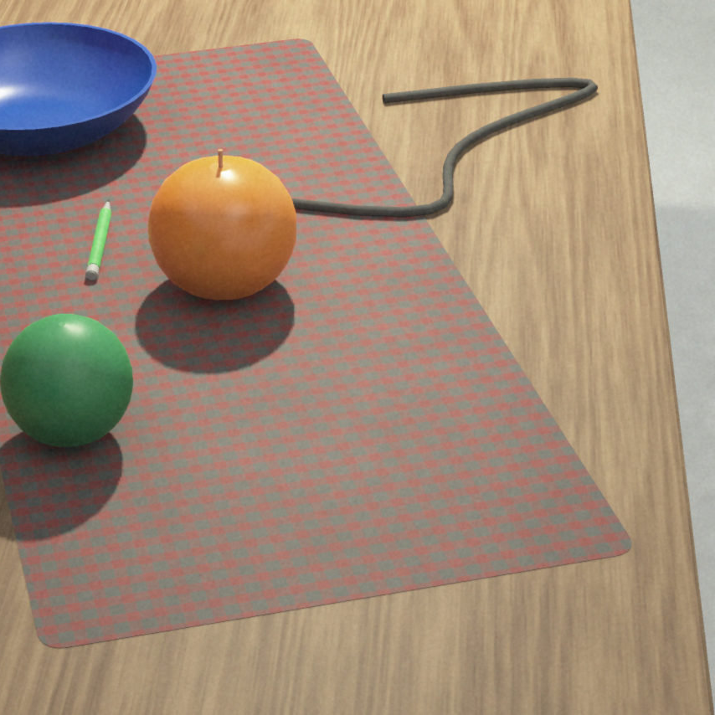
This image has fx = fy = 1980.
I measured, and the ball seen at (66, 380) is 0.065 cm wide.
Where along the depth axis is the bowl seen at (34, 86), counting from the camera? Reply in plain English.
The bowl seen at (34, 86) sits about 1.333 m away.
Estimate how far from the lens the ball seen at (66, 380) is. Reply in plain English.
The depth is 0.956 m.
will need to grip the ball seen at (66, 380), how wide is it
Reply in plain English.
It looks closer to 0.065 m, so I'd double-check that 0.065 cm.
